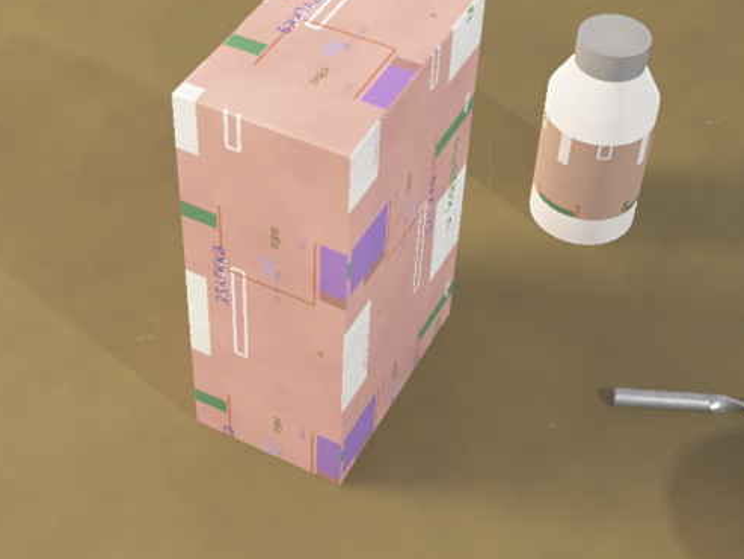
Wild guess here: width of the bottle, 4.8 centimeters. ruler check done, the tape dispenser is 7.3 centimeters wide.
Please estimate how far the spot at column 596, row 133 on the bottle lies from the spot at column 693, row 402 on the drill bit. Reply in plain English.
Roughly 11.7 centimeters in a straight line.
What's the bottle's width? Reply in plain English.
Somewhere near 4.6 centimeters.
